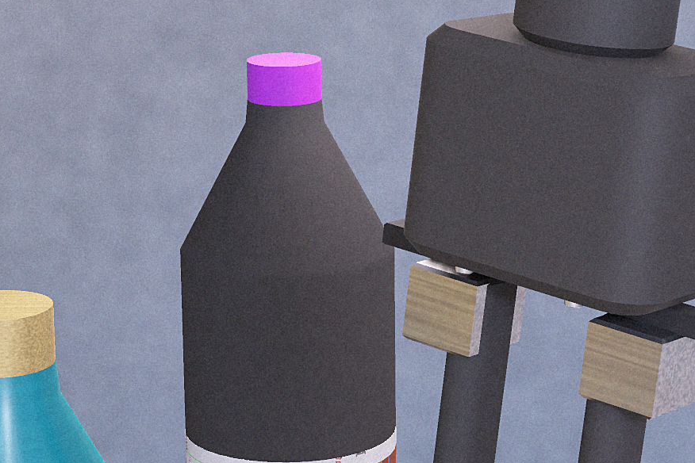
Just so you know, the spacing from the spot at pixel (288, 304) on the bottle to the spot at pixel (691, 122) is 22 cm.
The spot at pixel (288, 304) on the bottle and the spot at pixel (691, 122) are 22 cm apart.
